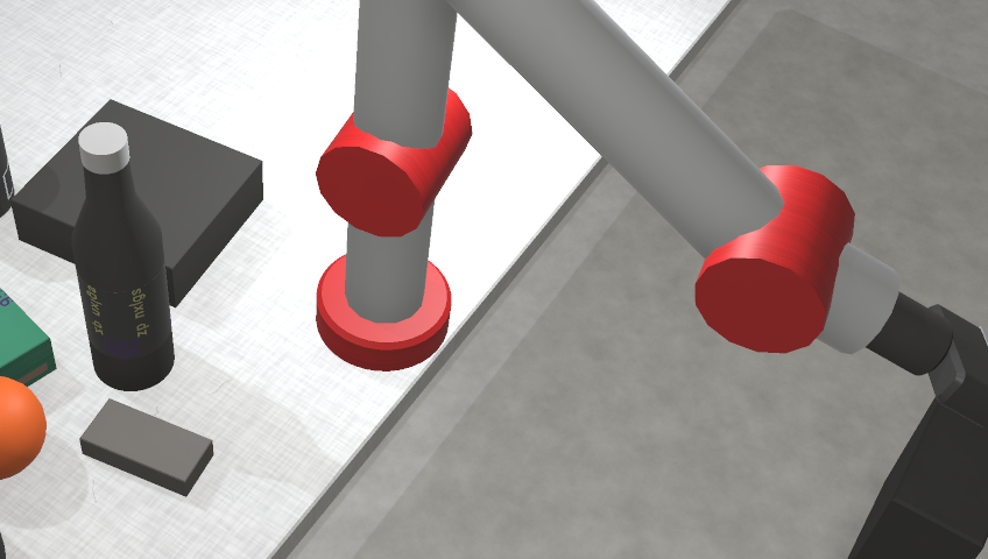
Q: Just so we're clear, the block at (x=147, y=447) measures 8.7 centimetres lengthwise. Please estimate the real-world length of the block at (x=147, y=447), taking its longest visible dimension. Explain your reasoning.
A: Real size = 8.7 cm, as given
So the length is 8.7 cm.
